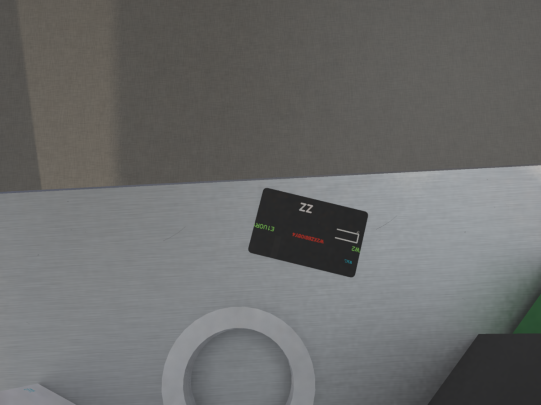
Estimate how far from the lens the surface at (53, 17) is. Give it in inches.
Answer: Maybe 60.2 inches.
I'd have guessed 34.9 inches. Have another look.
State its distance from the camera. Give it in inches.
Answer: That's 60.2 inches.
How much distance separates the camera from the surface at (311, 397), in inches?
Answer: 17.7 inches or so.
